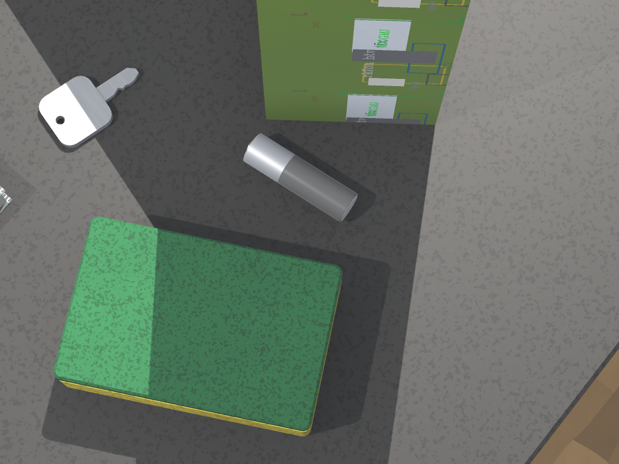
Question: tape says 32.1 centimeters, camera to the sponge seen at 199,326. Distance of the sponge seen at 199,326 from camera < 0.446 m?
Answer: Yes.

